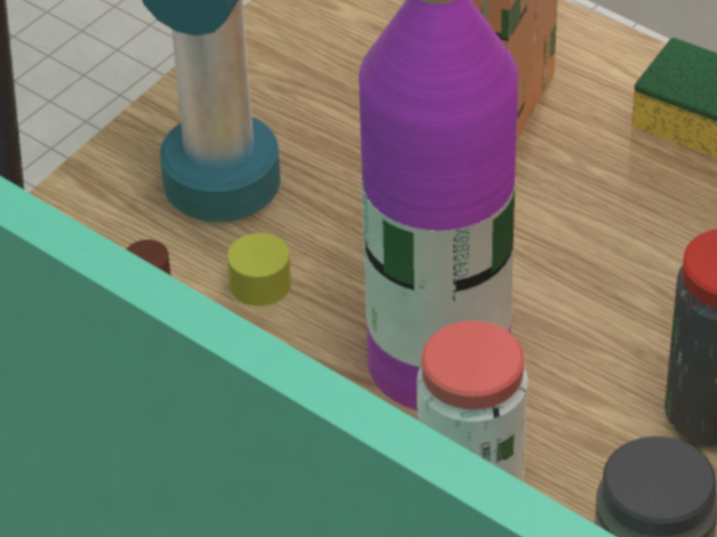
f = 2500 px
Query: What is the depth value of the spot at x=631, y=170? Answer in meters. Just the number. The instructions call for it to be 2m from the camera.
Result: 1.66
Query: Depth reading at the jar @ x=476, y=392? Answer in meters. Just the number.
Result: 1.38
